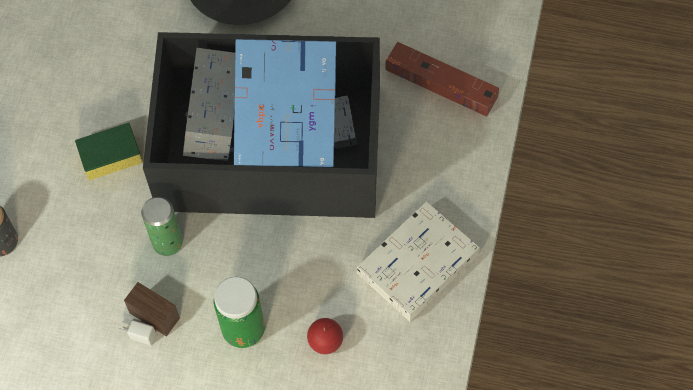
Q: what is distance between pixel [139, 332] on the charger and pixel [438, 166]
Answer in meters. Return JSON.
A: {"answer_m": 0.6}
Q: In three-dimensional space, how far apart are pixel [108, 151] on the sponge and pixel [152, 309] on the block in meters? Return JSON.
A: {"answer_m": 0.32}
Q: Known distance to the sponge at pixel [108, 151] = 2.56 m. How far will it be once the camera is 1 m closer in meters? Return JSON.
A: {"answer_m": 1.56}
